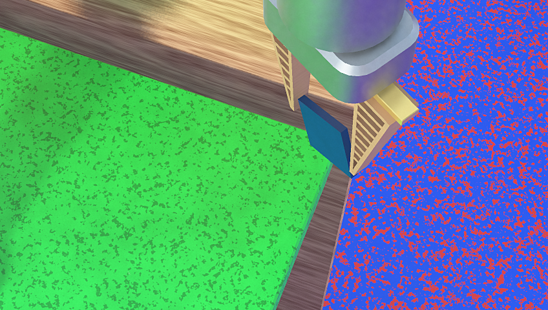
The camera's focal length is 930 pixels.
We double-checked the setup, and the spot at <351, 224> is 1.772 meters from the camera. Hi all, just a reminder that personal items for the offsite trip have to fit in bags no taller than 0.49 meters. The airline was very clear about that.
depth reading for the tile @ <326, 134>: 0.803 meters
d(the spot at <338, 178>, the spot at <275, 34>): 0.53 meters
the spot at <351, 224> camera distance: 1.772 meters
